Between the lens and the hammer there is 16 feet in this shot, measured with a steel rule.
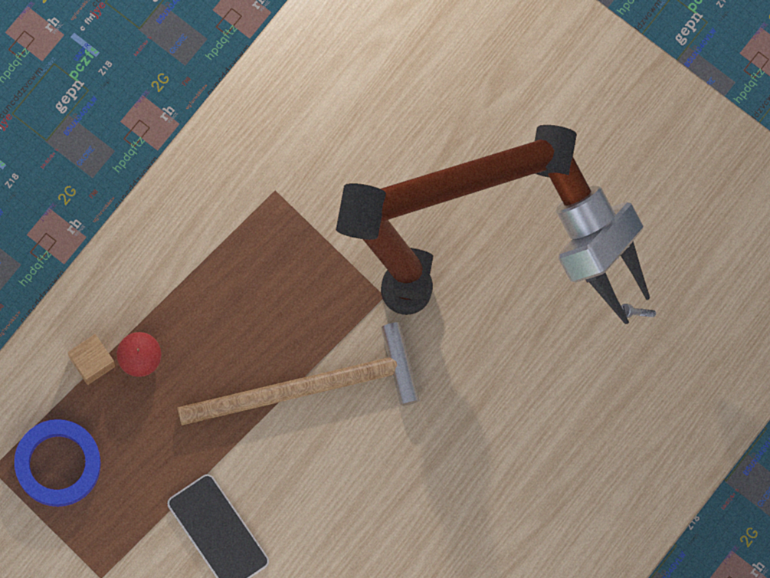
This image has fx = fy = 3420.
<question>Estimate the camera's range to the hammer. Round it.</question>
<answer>It's 16 feet away.</answer>
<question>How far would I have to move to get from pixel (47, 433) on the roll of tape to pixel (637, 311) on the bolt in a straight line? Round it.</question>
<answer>I get 3 feet.</answer>
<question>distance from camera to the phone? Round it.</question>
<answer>16 feet.</answer>
